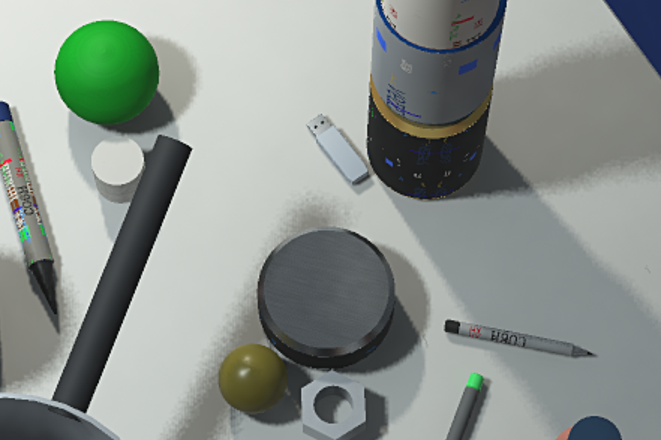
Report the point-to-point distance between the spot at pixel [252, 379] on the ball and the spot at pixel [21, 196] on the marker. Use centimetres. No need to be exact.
20 cm
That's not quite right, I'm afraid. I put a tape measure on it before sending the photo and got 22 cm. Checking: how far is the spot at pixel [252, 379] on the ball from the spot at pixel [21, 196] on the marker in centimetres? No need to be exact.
22 cm
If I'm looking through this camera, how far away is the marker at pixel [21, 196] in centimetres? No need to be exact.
172 cm
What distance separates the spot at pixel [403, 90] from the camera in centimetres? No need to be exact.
159 cm
